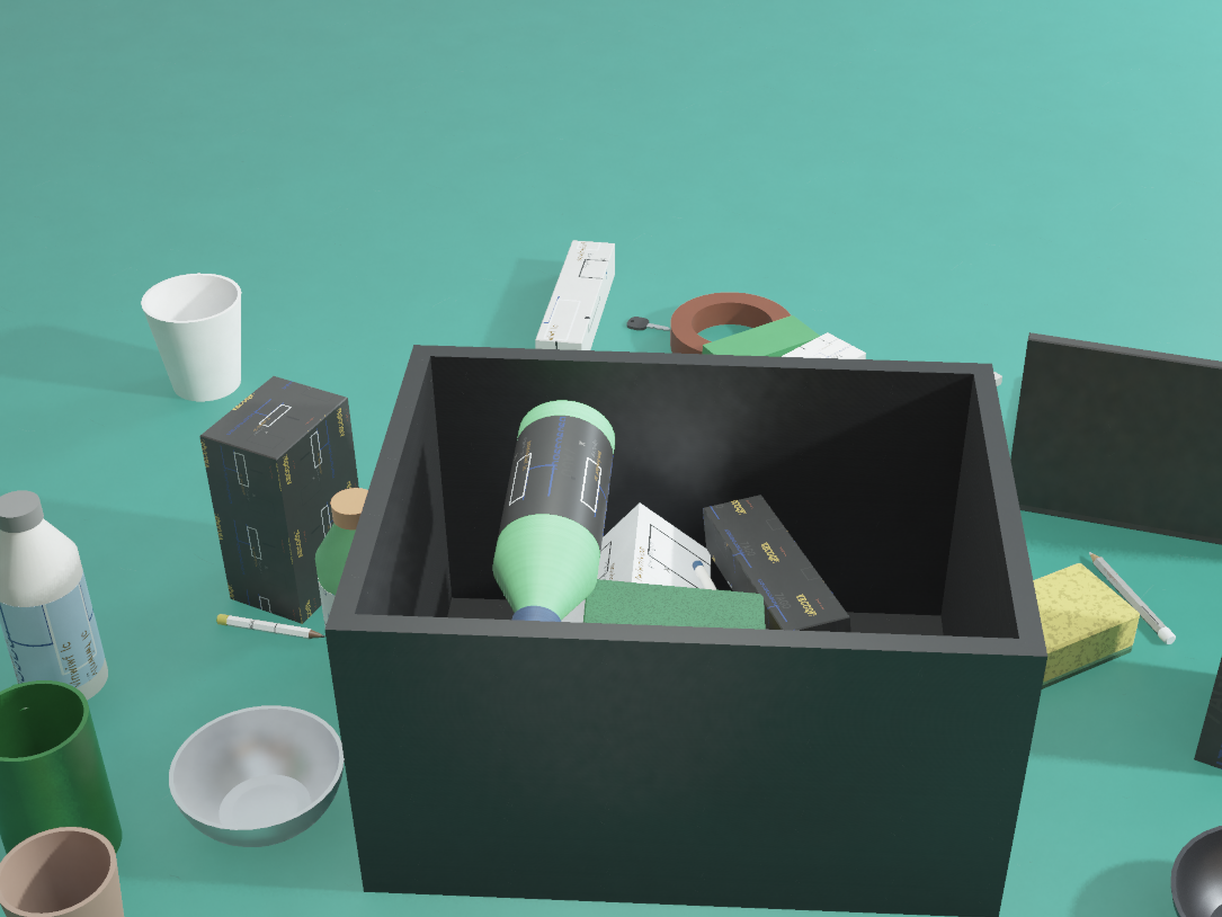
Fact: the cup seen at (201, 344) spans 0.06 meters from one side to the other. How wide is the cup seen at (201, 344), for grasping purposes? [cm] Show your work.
Real span = 6.0 cm, as given
There's nothing to calculate: the width is 6.0 cm.
